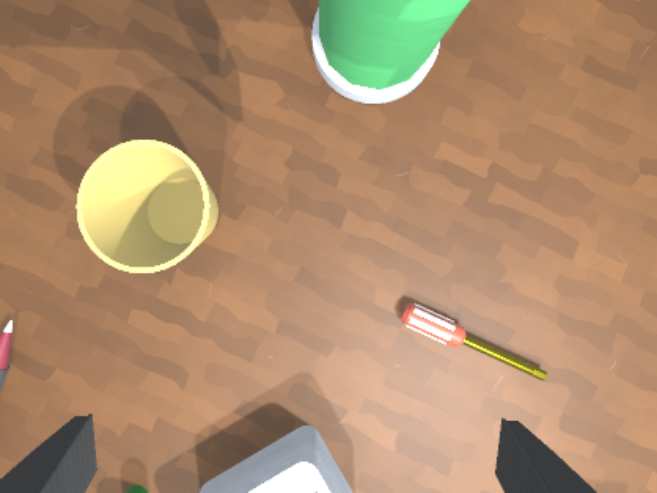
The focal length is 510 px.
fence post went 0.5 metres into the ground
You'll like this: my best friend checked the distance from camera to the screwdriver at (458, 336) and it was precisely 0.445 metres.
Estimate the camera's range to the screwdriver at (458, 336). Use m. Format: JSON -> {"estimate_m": 0.445}
